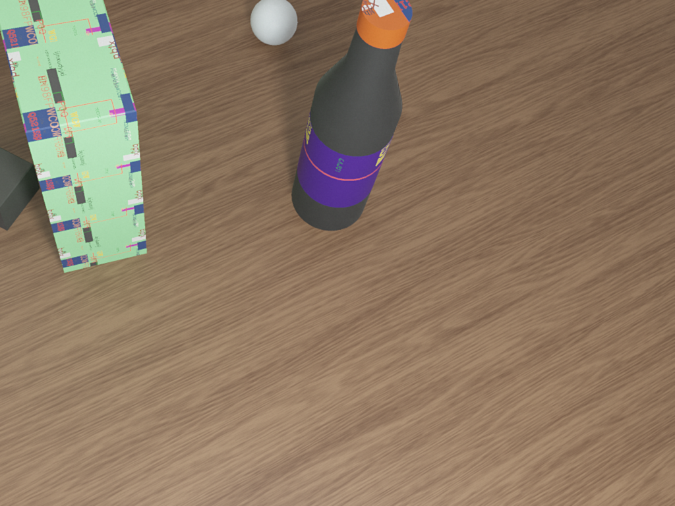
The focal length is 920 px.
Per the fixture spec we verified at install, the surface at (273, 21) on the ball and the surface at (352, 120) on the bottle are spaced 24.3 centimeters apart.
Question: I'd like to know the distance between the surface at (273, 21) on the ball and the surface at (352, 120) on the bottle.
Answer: 24.3 centimeters.

